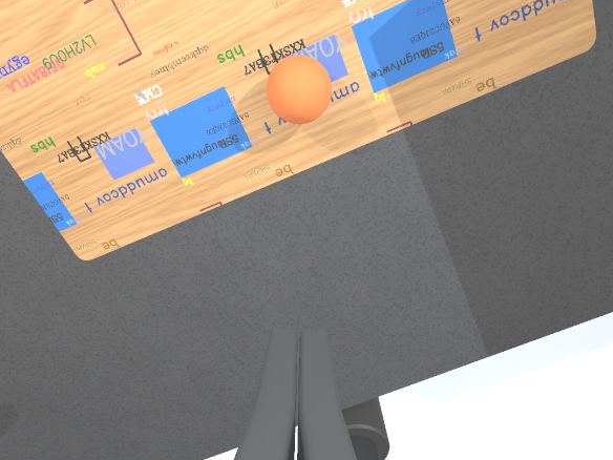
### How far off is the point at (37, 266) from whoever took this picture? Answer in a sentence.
Its depth is about 44.4 centimeters.

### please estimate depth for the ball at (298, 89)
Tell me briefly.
Looks like 32.4 centimeters.

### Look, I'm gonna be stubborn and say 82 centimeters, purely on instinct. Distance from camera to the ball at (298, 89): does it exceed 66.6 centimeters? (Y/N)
N

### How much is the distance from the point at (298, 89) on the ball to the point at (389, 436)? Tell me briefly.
53.1 centimeters or so.

